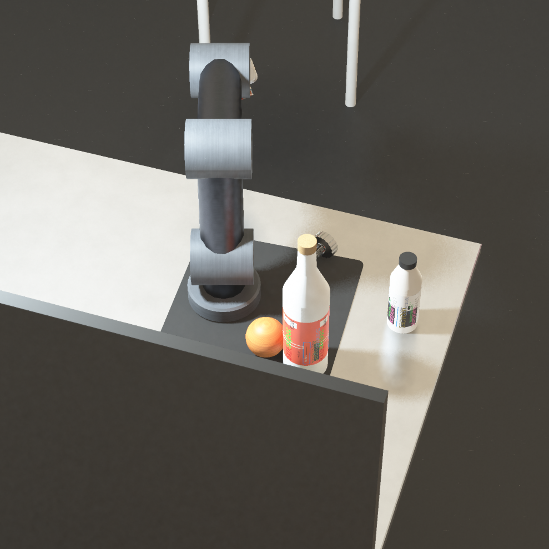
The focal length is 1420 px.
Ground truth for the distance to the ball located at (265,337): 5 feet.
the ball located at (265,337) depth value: 5 feet.
